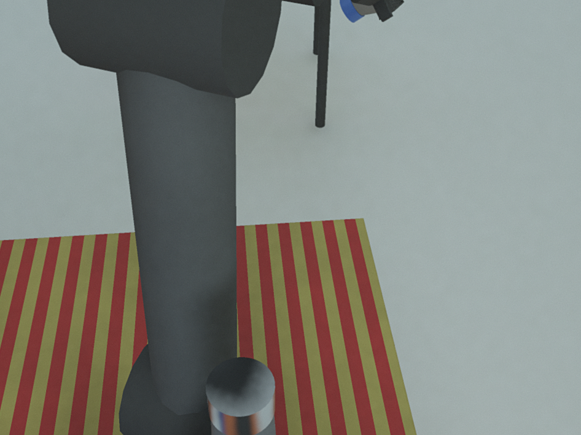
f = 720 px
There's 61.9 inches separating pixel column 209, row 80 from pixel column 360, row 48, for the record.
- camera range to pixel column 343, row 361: 20.3 inches
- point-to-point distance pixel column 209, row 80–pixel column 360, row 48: 61.9 inches
